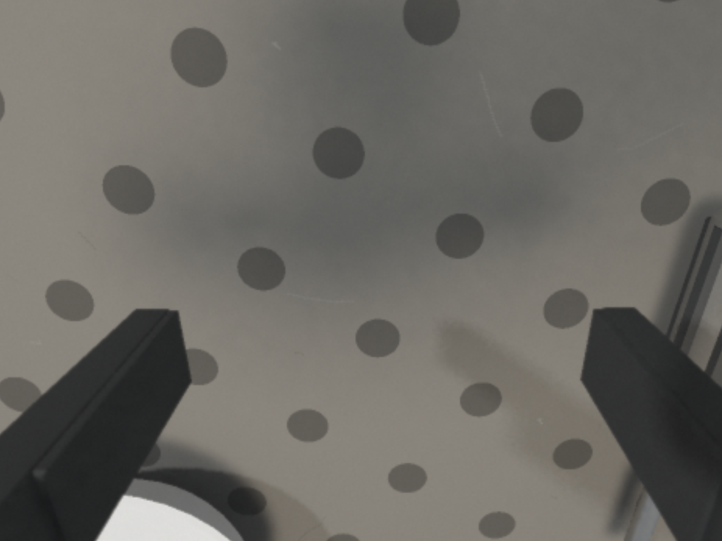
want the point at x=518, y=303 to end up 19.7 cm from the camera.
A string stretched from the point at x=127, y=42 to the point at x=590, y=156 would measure 13.3 cm.
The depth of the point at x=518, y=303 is 15 cm.
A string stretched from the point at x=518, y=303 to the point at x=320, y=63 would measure 9.6 cm.
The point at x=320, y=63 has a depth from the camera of 12.3 cm.
